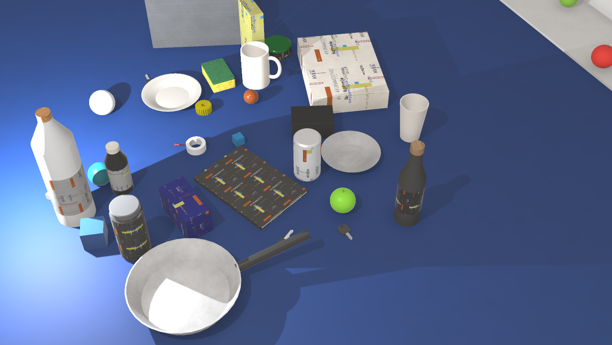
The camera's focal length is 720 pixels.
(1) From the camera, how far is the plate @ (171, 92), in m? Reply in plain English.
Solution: Roughly 2 meters.
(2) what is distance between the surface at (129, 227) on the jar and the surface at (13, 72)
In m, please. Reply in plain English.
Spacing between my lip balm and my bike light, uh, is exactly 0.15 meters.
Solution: Close to 0.83 meters.
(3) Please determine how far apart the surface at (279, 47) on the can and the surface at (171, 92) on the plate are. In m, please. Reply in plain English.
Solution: Close to 0.34 meters.
